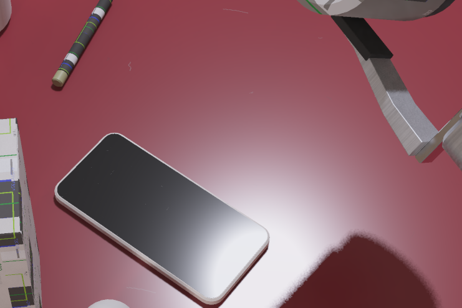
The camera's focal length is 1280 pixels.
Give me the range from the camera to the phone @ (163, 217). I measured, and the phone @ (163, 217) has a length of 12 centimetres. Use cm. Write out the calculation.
Actual size = 12.0 cm (given)
Edges: (81, 159), (245, 272)
Apparent size = √((245 - 81)² + (272 - 159)²) = 199 px
Distance from the camera = focal length · actual size / apparent size = 1280 · 12.0 / 199 = 77.2 cm
